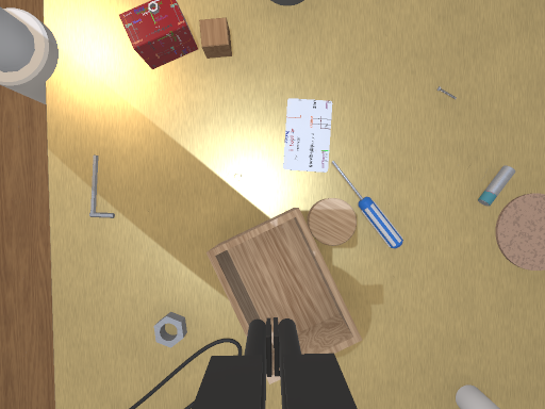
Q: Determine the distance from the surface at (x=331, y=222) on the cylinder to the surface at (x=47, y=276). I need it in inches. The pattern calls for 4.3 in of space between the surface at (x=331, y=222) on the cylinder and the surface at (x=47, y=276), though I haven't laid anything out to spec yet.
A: 40.5 in
